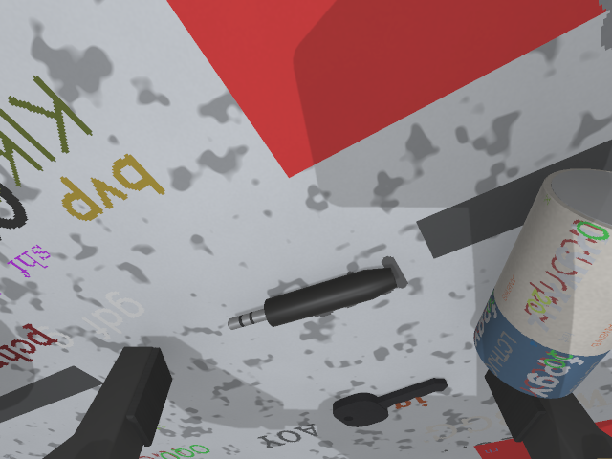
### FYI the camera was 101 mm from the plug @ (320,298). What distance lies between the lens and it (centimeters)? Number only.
10.1

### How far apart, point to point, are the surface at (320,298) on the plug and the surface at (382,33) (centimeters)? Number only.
6.9

